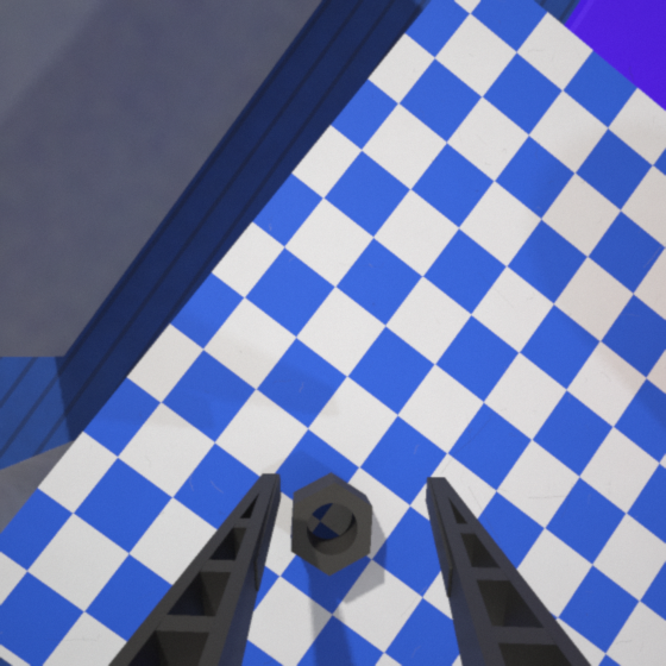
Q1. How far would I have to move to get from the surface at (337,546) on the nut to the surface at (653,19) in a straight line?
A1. 23.5 cm

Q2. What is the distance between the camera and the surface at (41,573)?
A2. 15.5 cm

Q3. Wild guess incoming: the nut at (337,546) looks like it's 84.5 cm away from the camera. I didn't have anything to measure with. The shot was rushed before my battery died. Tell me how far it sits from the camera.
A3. 15.8 cm

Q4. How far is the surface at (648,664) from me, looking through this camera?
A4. 17.5 cm

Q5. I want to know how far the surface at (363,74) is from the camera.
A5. 88.2 cm

